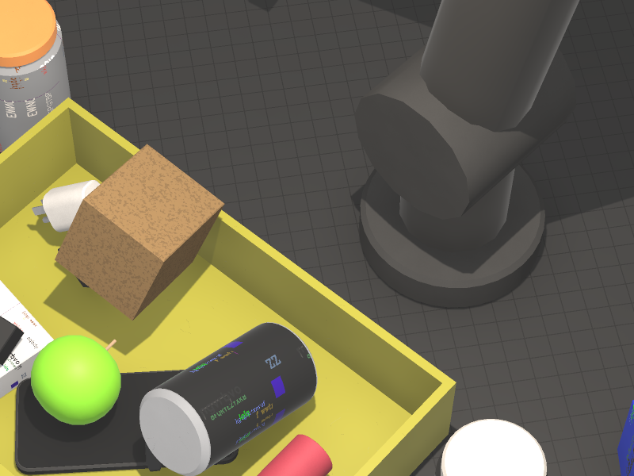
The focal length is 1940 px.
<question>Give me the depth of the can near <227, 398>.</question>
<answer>132.3 centimeters</answer>
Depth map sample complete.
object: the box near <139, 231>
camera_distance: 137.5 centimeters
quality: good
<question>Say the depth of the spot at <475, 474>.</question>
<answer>126.5 centimeters</answer>
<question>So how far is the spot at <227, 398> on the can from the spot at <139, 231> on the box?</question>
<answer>13.6 centimeters</answer>
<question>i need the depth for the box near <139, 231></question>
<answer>137.5 centimeters</answer>
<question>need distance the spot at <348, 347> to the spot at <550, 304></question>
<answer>17.2 centimeters</answer>
